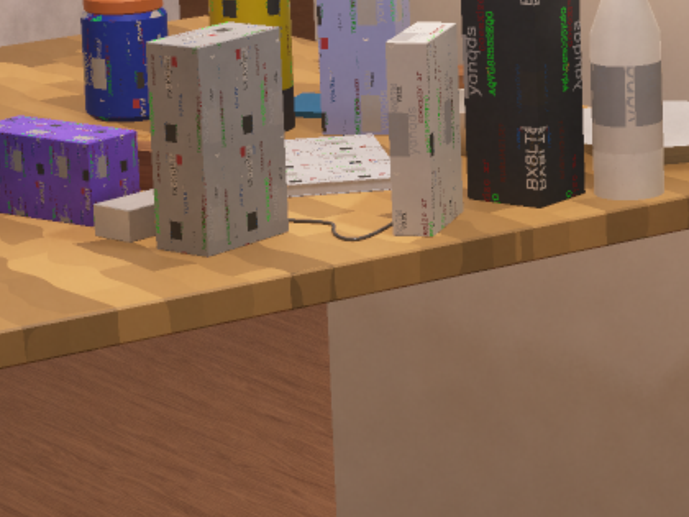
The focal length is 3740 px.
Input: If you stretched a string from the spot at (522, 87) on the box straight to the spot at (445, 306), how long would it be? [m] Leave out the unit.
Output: 1
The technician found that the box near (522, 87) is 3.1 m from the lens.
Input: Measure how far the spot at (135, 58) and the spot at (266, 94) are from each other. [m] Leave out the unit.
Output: 0.5
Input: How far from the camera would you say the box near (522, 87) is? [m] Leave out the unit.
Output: 3.1
